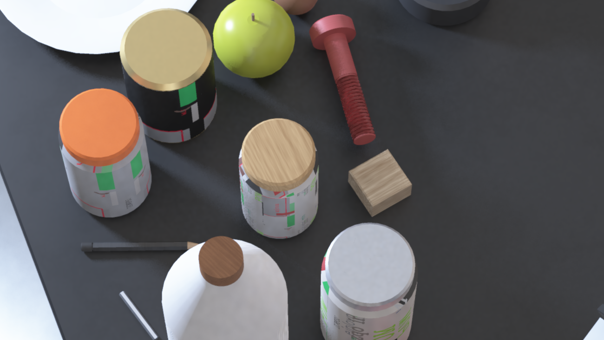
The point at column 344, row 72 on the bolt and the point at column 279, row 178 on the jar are 0.5 feet apart.
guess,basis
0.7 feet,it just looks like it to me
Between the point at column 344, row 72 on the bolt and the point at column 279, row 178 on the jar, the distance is 0.5 feet.
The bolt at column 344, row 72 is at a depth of 5.9 feet.
